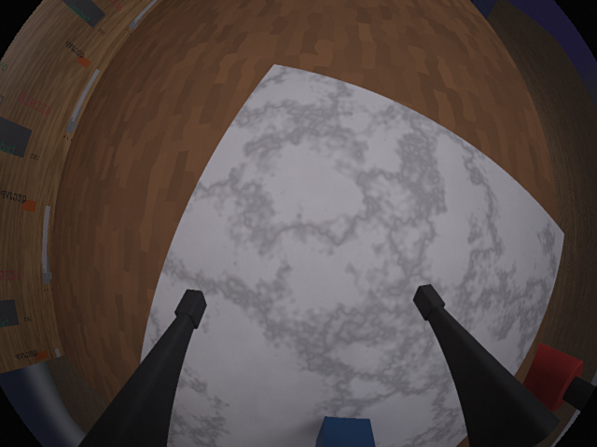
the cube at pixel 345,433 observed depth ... 9.3 cm
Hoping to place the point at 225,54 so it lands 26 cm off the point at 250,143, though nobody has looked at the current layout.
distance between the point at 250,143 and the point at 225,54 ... 12.5 cm
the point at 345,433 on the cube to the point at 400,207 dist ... 16.4 cm
